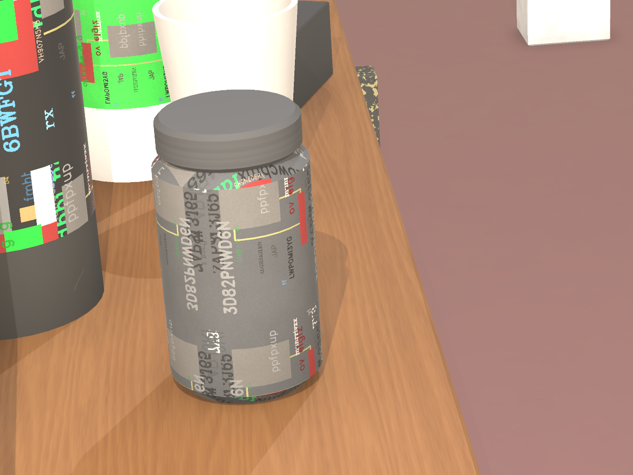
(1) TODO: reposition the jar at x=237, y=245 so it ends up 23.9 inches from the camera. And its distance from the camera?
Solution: about 26.9 inches
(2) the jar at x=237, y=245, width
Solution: about 2.4 inches
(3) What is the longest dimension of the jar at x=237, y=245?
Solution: about 4.8 inches
